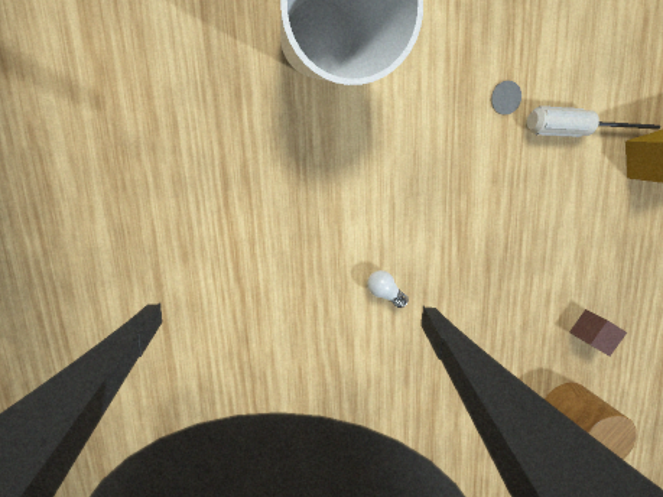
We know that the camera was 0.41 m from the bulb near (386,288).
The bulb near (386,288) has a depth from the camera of 0.41 m.
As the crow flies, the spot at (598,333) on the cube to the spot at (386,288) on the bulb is 0.225 m.
